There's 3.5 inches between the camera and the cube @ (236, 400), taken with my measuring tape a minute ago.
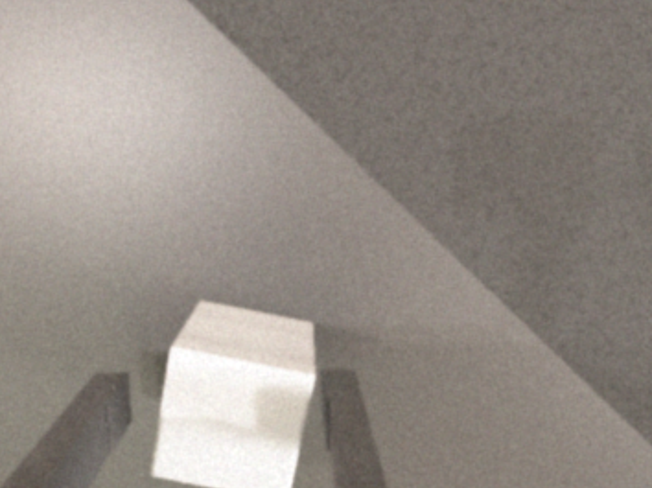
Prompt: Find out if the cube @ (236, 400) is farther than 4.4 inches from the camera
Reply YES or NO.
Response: NO

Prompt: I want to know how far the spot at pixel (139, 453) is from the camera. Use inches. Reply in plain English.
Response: The camera is 4.7 inches from the spot at pixel (139, 453).

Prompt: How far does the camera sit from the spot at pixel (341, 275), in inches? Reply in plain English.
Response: The depth is 4.4 inches.

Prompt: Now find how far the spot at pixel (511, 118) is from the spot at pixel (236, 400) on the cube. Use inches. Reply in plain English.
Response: It comes to 3.2 inches.

